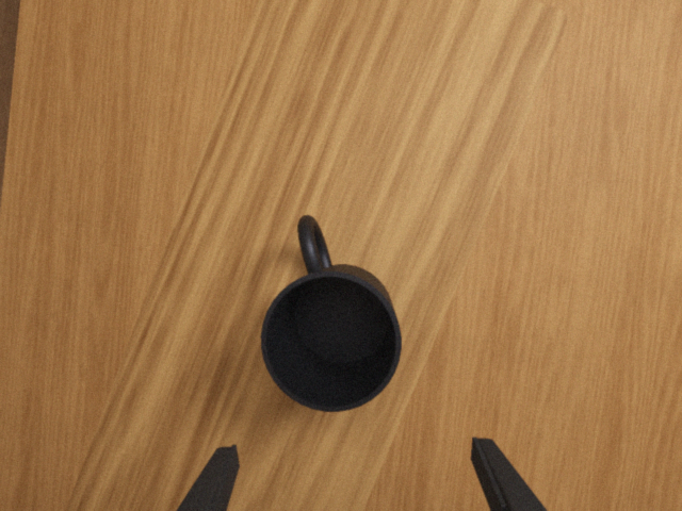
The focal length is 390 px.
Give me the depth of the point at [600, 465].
29.1 cm.
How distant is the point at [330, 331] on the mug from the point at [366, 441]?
9 cm.
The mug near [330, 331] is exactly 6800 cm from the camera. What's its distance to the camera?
It looks closer to 30.1 cm, so I'd double-check that 6800 cm.
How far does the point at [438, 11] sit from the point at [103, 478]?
45.3 cm.
